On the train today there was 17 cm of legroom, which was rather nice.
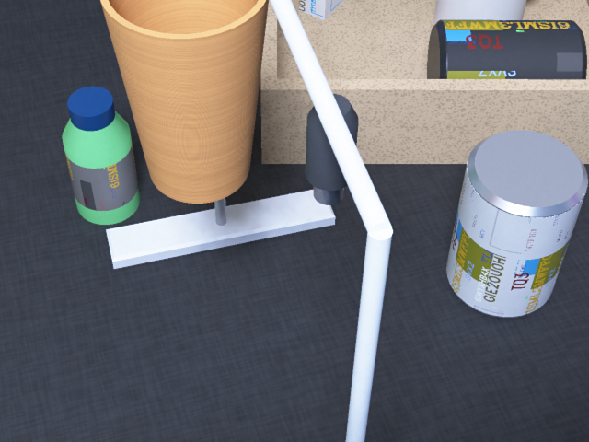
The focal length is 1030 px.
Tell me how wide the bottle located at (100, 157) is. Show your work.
Distance: about 70.2 cm
Edge pixels: (67, 161), (131, 148)
Size in pixels = sqrt((131 - 67)^2 + (161 - 148)^2) = 65 px
Actual size = distance * size in pixels / focal length = 70.2 * 65 / 1030 = 4.4 cm
